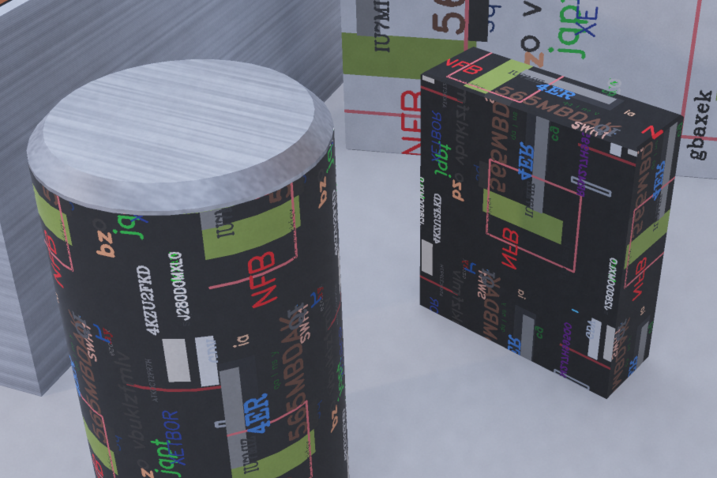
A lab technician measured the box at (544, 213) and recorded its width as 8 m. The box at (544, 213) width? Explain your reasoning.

8 m can't be right, so I'll go by the picture.
Distance ≈ 34.0 cm
Endpoints: (420, 205), (665, 241)
Span in pixels = √((665 - 420)² + (241 - 205)²) = 248 px
Focal length ≈ 1080 px
True span = distance · span in pixels / focal length = 34.0 · 248 / 1080 = 7.8 cm
